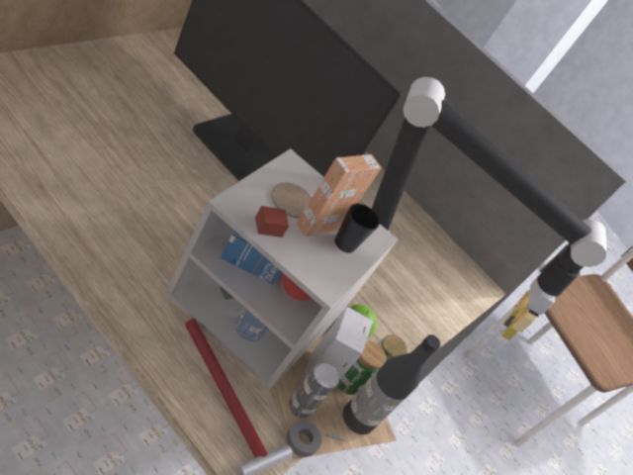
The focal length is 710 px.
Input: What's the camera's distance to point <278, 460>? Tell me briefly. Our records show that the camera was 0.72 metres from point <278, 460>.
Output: 0.72 metres, as you mentioned.
